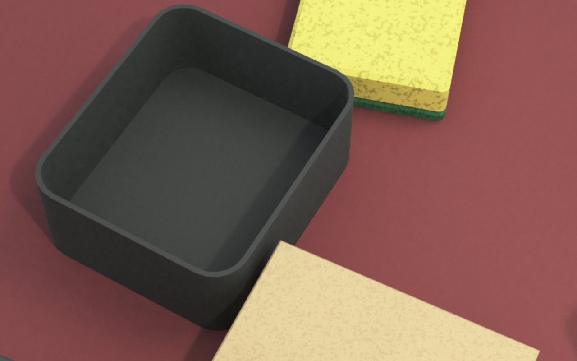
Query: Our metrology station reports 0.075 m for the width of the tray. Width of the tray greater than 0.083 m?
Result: No
